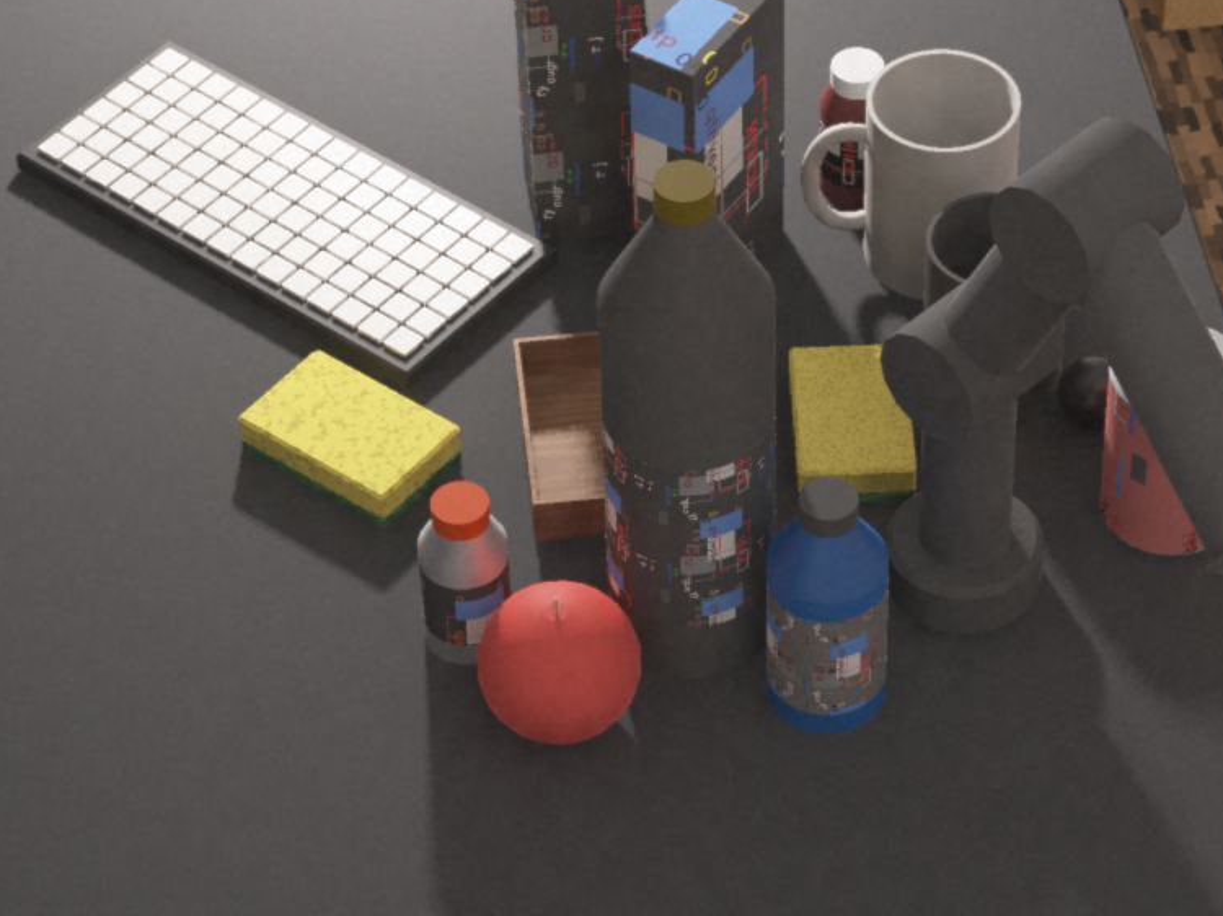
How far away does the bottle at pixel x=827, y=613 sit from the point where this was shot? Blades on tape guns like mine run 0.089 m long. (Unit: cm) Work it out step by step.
True size ≈ 6.0 cm
Opposite edges: (767, 604), (886, 604)
Apparent size = 886 − 767 = 119 px
Focal length ≈ 4410 px
Distance = focal length × true size / apparent size = 4410 × 6.0 / 119 = 222.4 cm
